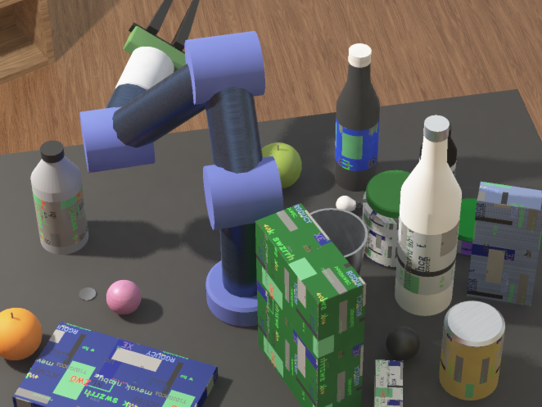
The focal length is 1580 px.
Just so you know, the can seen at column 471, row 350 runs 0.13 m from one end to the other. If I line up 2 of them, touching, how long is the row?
0.26 m
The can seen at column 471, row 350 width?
0.08 m
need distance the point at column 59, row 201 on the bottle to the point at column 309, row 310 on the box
0.46 m
